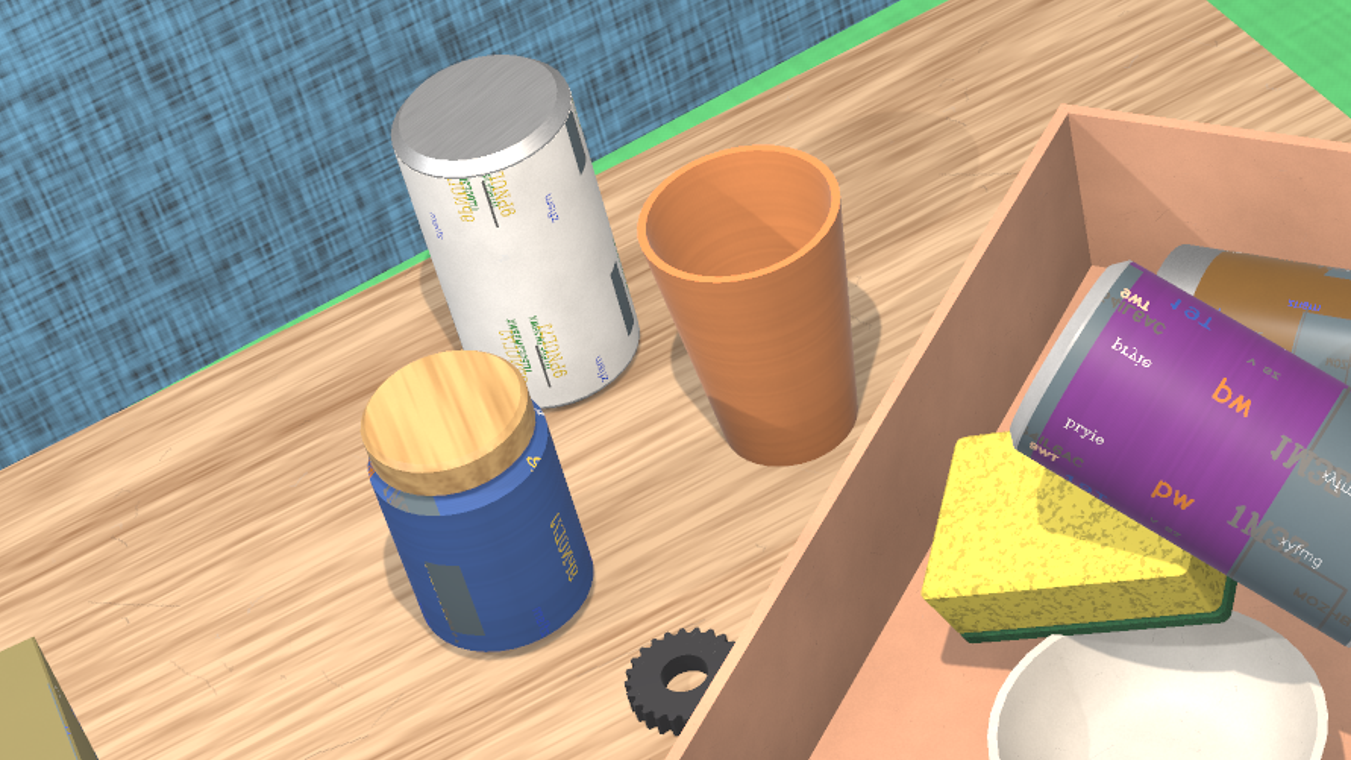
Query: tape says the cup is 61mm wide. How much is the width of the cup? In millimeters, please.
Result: 61mm
